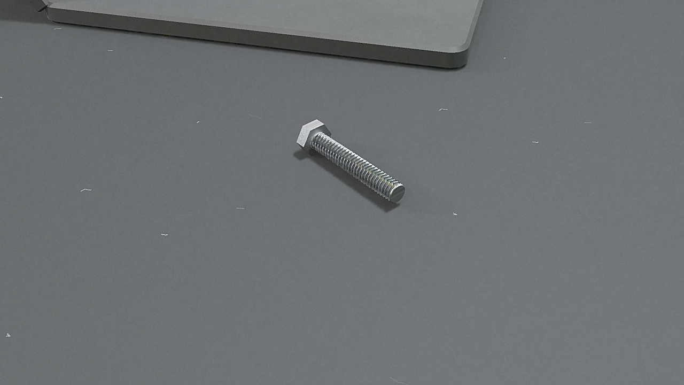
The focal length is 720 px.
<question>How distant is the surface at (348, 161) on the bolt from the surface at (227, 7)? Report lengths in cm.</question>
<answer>15</answer>
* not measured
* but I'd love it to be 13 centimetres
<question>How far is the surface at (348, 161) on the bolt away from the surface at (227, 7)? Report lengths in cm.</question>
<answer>15</answer>
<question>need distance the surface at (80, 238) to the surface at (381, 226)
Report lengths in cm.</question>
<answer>10.7</answer>
